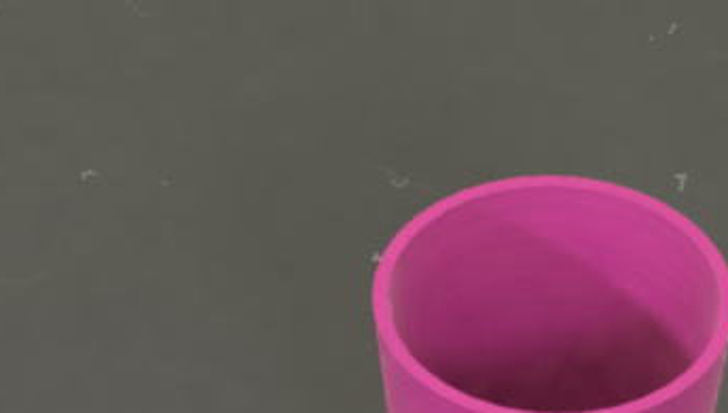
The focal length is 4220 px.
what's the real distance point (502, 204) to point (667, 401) 0.067 m
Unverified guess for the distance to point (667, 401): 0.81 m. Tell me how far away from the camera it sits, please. 0.815 m
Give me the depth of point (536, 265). 0.872 m
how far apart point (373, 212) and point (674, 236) 0.174 m
